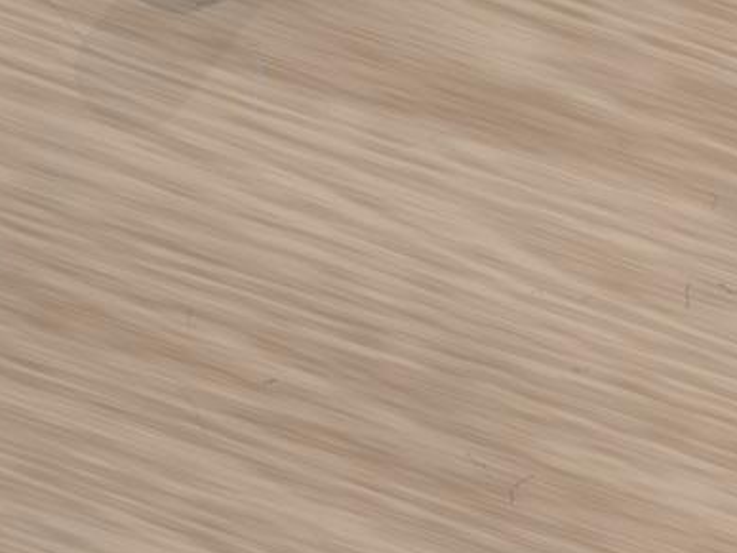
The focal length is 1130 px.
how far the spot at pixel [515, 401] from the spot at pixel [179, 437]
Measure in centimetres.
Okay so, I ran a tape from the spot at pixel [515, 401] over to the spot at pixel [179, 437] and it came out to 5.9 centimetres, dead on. 5.9 cm
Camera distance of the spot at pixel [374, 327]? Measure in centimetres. 19.8 cm
